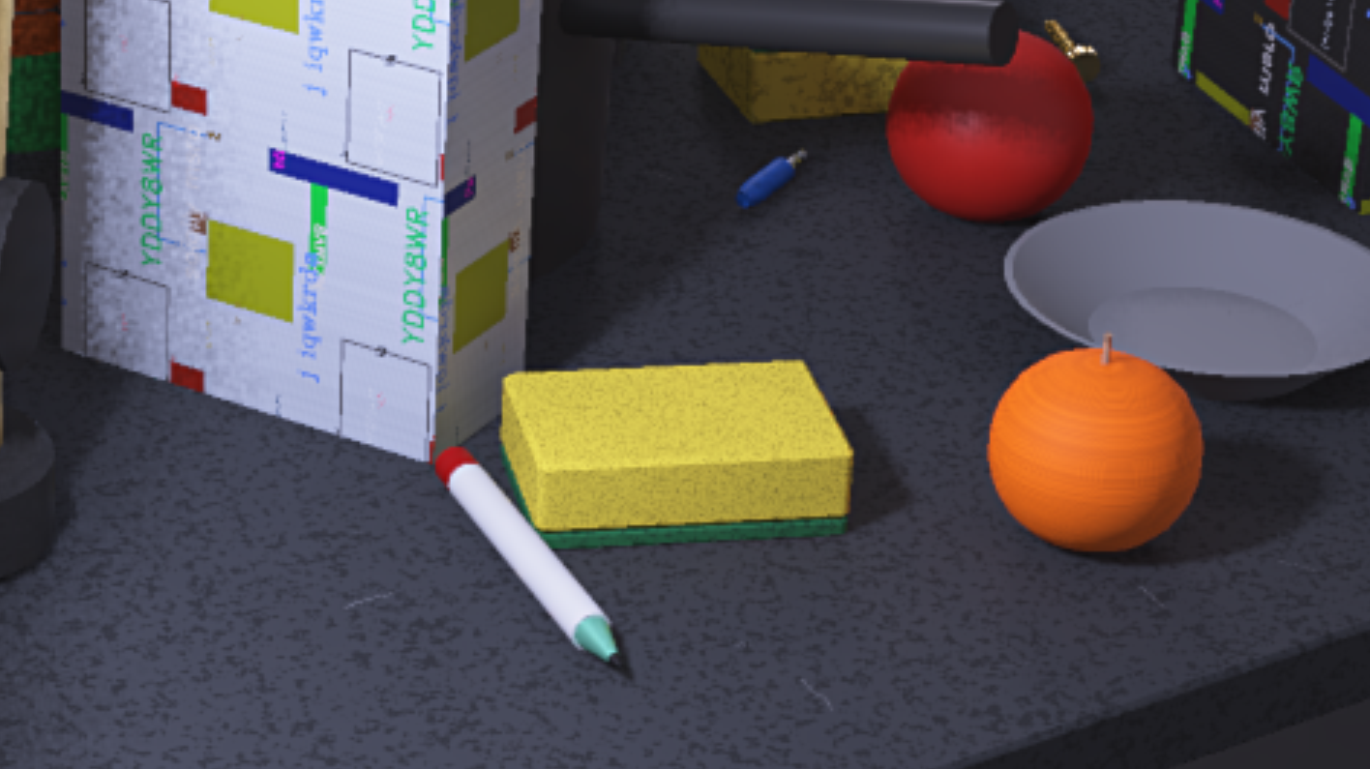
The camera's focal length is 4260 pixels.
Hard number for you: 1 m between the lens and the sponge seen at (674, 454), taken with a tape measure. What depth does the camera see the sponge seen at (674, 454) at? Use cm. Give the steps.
Distance from the camera = 100.0 cm (as stated)
There's nothing to calculate: the depth is 100.0 cm.
